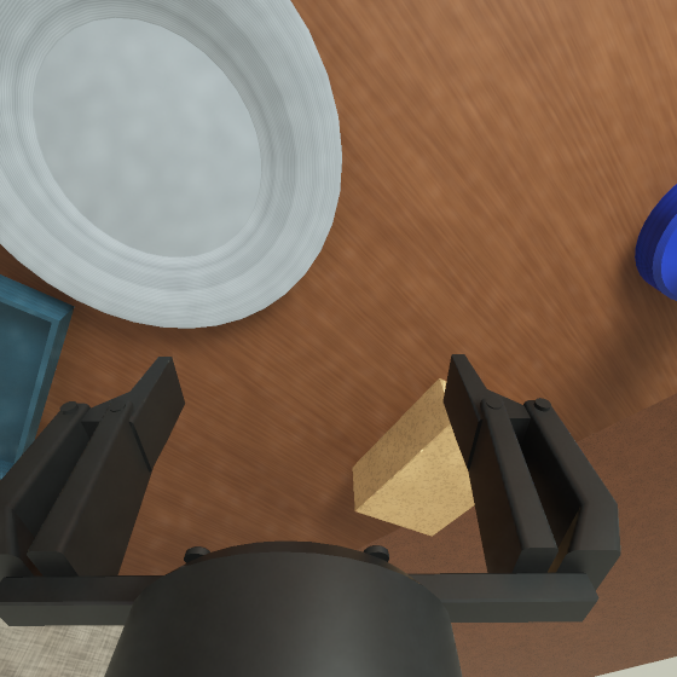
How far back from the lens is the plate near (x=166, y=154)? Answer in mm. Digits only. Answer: 212
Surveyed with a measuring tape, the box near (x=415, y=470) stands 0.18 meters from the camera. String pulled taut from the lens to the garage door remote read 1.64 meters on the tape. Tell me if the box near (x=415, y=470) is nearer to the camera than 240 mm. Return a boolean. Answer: True
